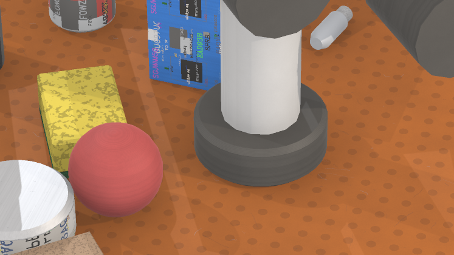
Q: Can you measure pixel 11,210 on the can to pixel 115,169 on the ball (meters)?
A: about 0.08 m
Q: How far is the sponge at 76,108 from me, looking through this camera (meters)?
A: about 1.58 m
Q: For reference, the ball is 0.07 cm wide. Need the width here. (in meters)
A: Roughly 0.07 m. The 0.07 cm figure must have the wrong number or unit.
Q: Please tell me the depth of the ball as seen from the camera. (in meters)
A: about 1.49 m
